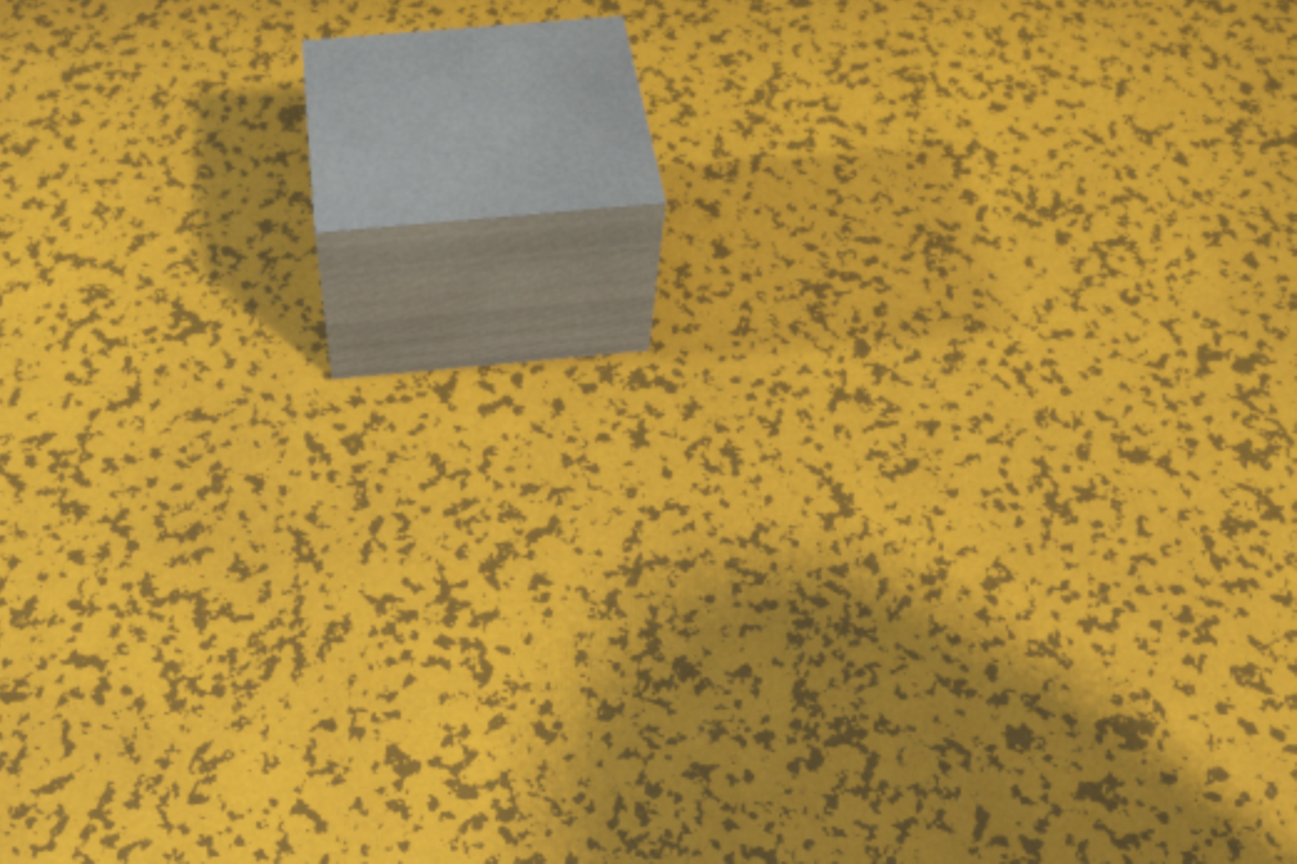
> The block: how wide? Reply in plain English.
Roughly 4.5 centimetres.
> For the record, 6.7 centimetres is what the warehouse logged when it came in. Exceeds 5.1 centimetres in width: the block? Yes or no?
yes
